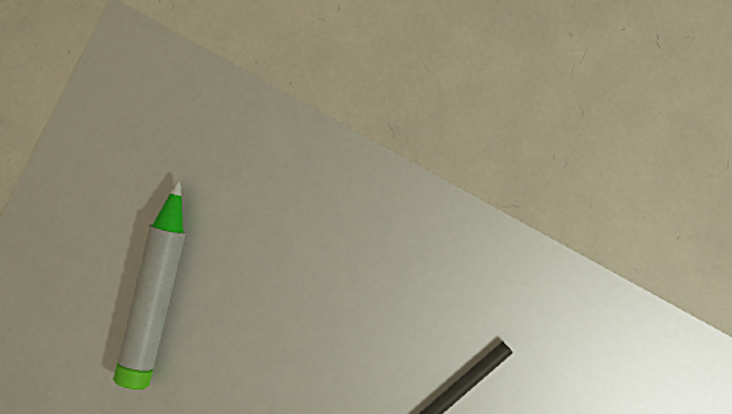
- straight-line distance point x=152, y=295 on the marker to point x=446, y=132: 5.6in
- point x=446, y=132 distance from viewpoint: 15.4in
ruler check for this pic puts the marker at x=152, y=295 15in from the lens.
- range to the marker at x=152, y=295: 15in
